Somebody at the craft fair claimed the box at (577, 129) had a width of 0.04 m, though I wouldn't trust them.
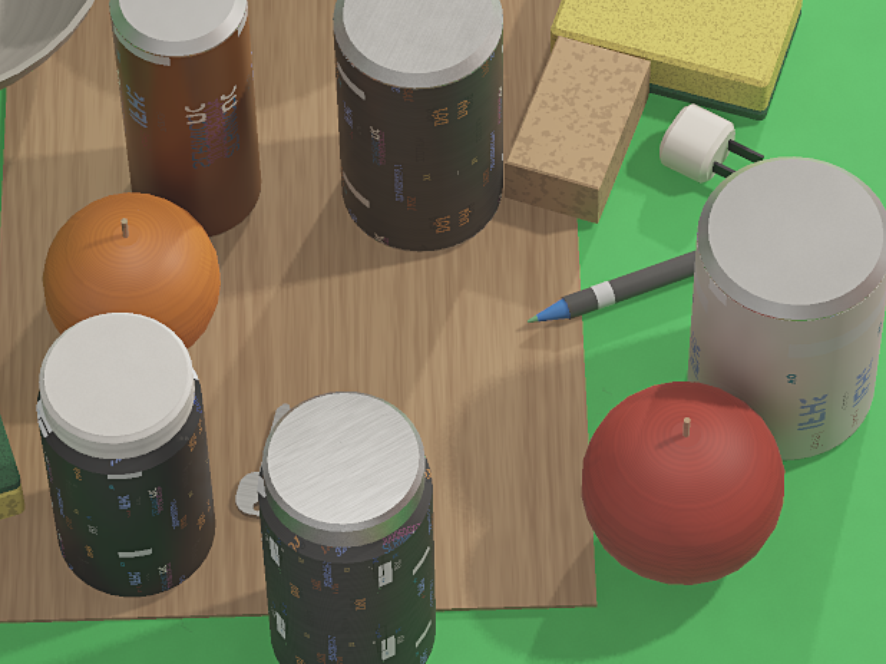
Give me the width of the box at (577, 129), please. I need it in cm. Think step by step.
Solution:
Depth ≈ 173.7 cm
Edges: (528, 109), (626, 149)
Apparent size = √((626 − 528)² + (149 − 109)²) = 106 px
Focal length ≈ 4270 px
True size = depth × apparent size / focal length = 173.7 × 106 / 4270 = 4.3 cm
